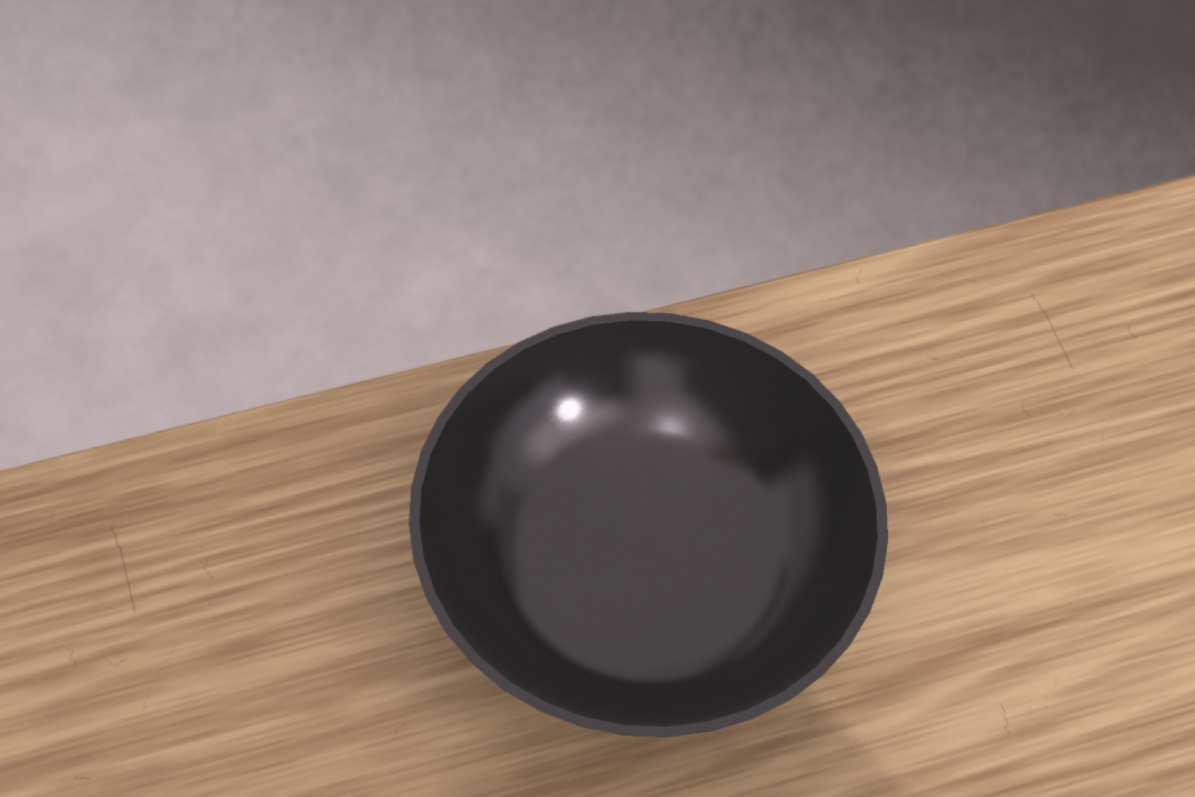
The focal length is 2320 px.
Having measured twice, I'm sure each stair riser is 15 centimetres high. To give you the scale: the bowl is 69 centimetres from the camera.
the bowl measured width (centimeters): 13
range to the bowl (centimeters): 69
